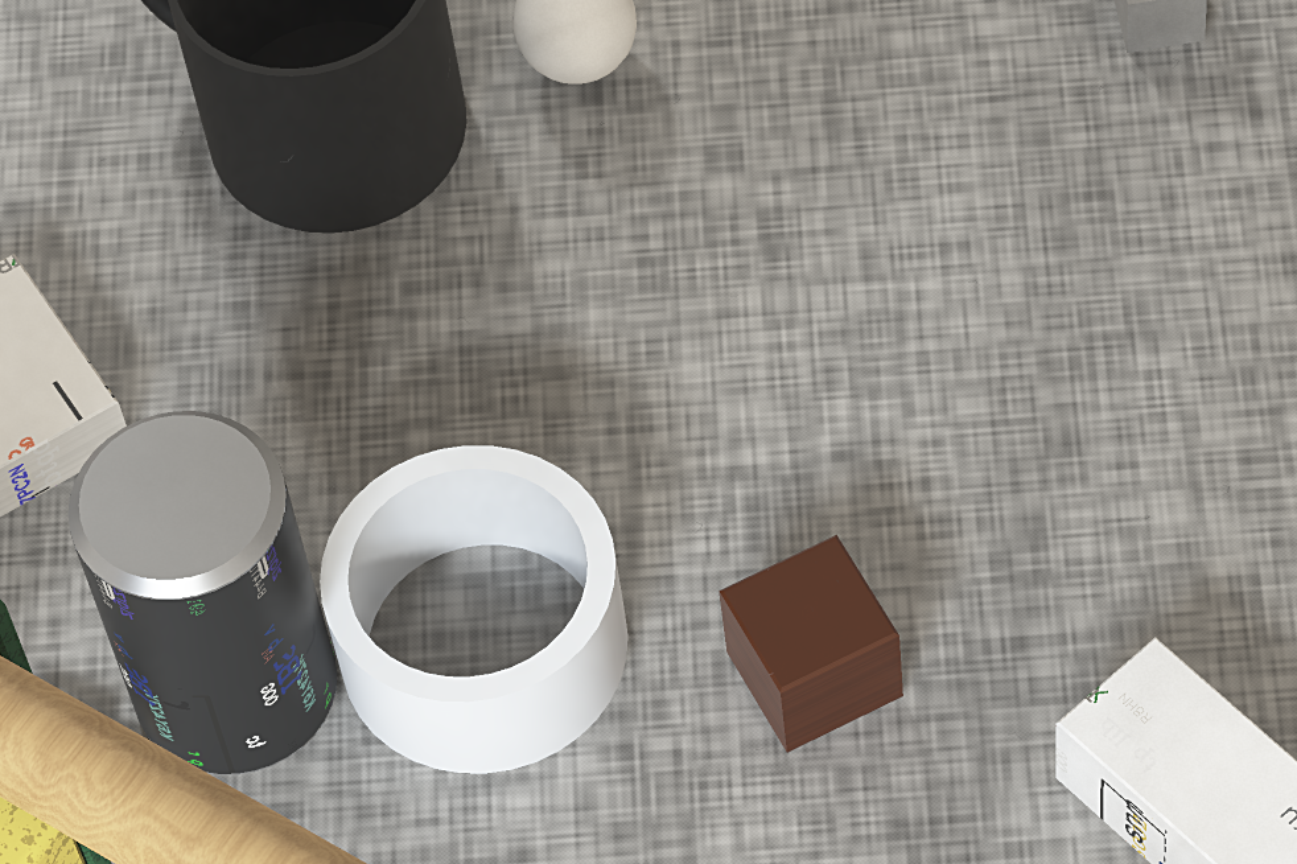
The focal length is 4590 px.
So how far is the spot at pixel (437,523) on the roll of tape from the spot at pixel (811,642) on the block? Roughly 0.5 feet.
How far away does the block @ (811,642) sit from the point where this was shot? Somewhere near 4.7 feet.
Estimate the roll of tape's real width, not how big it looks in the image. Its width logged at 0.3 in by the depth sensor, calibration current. 0.3 in can't be right. It looks like about 0.3 feet.
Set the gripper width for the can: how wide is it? Somewhere near 0.2 feet.
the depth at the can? Somewhere near 4.5 feet.
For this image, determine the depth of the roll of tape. It's 4.9 feet away.
